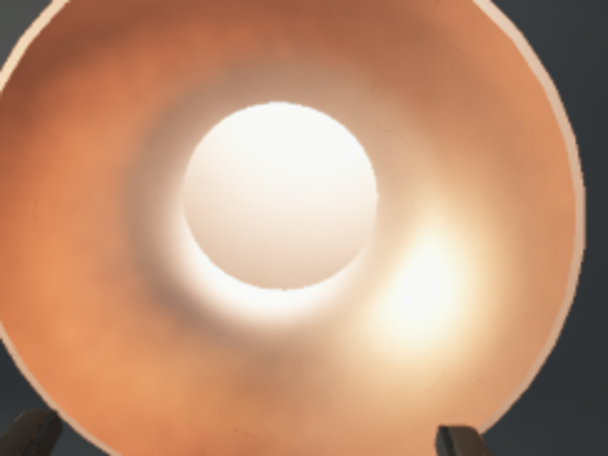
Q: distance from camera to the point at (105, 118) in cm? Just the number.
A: 18
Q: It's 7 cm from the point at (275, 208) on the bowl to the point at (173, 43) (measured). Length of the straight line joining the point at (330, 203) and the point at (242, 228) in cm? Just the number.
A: 3.3
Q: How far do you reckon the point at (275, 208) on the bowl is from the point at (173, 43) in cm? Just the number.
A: 7
